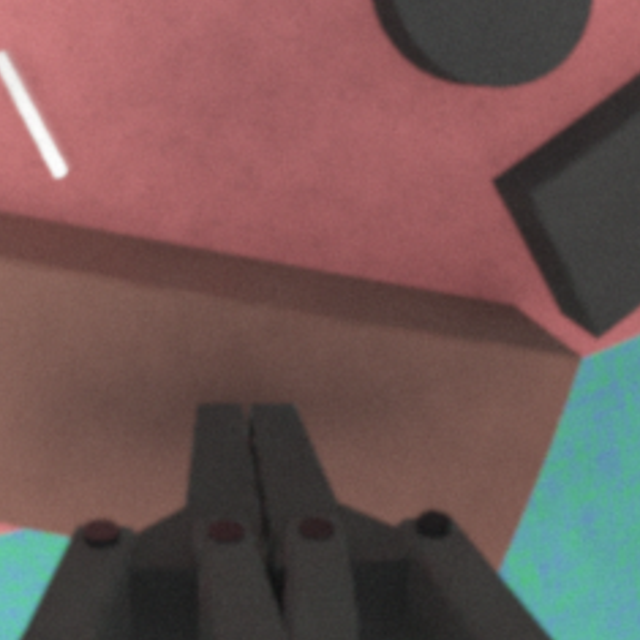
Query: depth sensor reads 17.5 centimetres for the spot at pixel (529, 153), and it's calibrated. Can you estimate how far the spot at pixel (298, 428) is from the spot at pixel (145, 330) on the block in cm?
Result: 3.5 centimeters
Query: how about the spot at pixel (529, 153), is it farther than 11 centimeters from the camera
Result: yes
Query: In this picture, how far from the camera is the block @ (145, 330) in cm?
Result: 13.4 centimeters
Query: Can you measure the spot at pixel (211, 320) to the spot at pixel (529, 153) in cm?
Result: 9.1 centimeters
